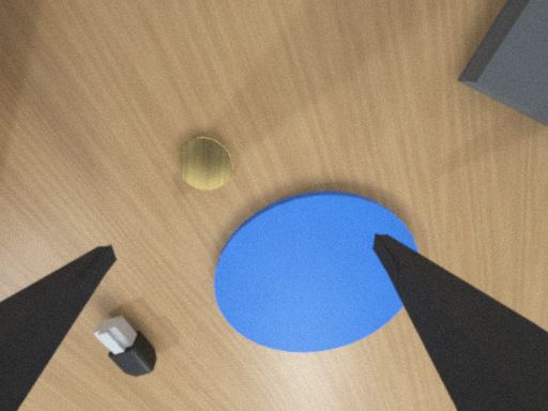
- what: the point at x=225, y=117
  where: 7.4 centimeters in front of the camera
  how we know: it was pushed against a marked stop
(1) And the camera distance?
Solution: 7.4 centimeters
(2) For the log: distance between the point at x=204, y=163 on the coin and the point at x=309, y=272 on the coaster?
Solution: 5.2 centimeters
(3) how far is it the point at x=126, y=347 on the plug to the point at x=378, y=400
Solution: 12.9 centimeters
